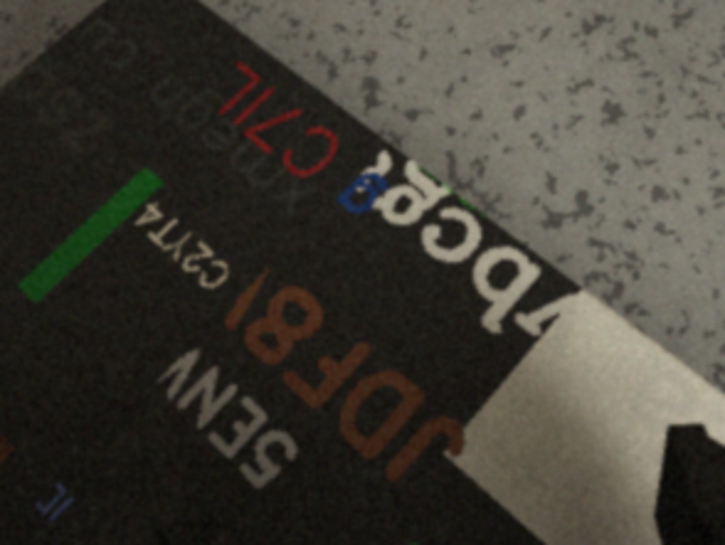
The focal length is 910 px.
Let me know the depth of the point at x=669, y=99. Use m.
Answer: About 0.219 metres.
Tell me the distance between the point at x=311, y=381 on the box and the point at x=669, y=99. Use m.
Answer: About 0.119 metres.
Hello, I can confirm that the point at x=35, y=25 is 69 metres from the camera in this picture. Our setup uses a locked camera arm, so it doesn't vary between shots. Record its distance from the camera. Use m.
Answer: That 69 metres doesn't fit this picture. I'd estimate 0.256 metres.
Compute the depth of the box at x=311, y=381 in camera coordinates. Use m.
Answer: About 0.165 metres.
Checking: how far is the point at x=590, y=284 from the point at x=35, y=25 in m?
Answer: About 0.169 metres.
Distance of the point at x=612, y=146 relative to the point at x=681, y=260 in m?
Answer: About 0.033 metres.
